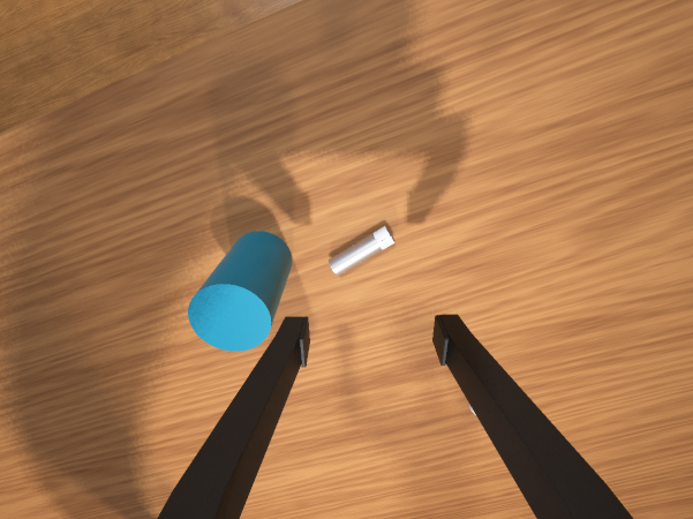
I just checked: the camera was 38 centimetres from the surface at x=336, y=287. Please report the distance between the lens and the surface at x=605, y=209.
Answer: 33.6 centimetres
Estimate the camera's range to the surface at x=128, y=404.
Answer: 46.4 centimetres
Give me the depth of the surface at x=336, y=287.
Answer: 38 centimetres
